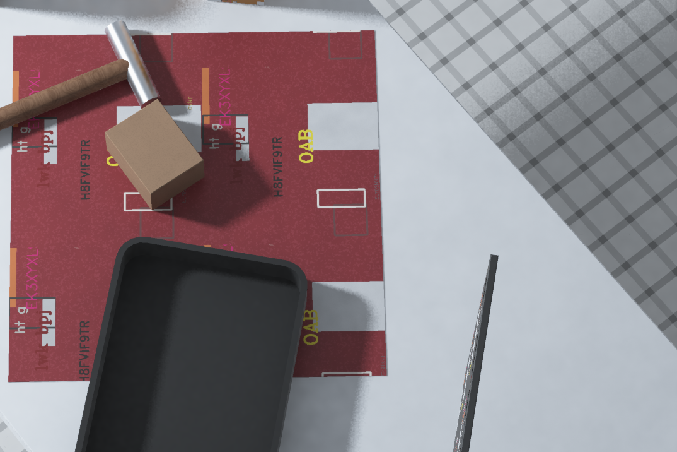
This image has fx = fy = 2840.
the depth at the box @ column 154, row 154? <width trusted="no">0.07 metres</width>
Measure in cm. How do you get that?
True span ≈ 8.2 cm
Edges: (126, 175), (183, 133)
Span in the image = √((183 - 126)² + (175 - 133)²) = 71 px
Distance = focal length × true span / span in the image = 2840 × 8.2 / 71 = 328.0 cm
